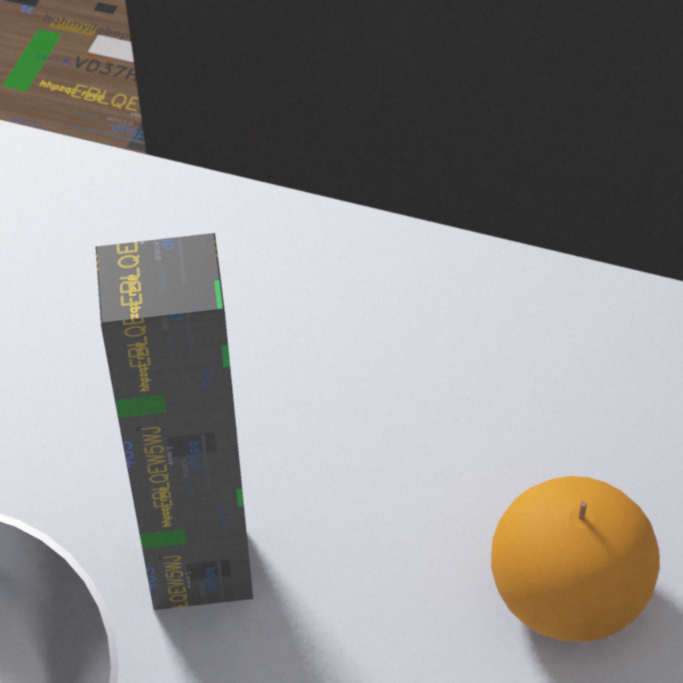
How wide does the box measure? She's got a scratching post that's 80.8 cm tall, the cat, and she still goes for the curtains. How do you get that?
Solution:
Depth ~ 67.7 cm
Edge pixels: (120, 428), (234, 415)
Size in pixels = sqrt((234 - 120)**2 + (428 - 415)**2) = 115 px
Focal length ~ 1810 px
Actual size = depth * size in pixels / focal length = 67.7 * 115 / 1810 = 4.3 cm
